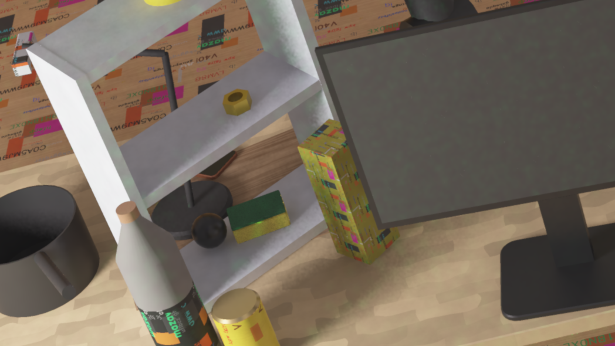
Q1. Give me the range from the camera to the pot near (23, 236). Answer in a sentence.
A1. The pot near (23, 236) is at a depth of 2.9 m.

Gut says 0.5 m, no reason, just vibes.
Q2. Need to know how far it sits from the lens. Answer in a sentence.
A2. The pot near (23, 236) has a depth from the camera of 2.9 m.

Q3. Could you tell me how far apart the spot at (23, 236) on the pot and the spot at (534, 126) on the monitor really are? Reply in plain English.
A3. Straight-line distance, the spot at (23, 236) on the pot to the spot at (534, 126) on the monitor: 1 m.

